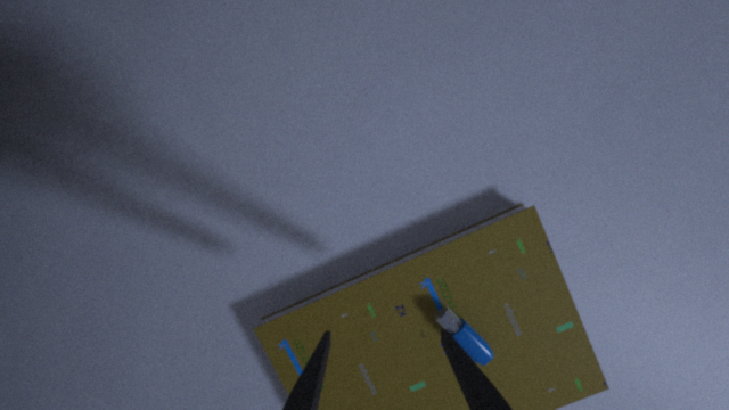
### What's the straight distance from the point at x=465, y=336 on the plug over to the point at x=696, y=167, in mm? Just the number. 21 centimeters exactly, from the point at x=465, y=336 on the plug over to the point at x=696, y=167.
210

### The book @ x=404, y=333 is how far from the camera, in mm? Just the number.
208

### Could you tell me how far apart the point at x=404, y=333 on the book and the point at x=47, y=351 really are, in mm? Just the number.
299

